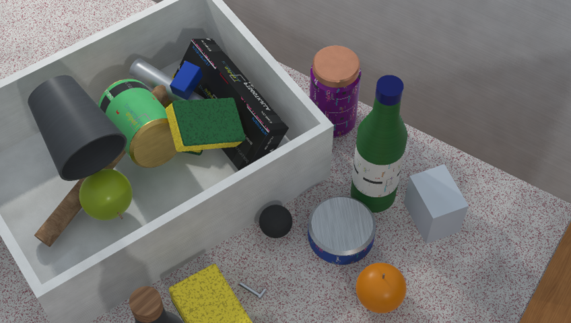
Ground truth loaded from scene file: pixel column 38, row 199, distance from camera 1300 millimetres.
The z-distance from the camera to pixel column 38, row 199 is 1300 millimetres.
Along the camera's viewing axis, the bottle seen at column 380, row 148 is 1150 millimetres out.
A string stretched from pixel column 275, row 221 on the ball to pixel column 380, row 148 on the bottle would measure 193 millimetres.
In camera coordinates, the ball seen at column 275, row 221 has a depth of 1229 millimetres.
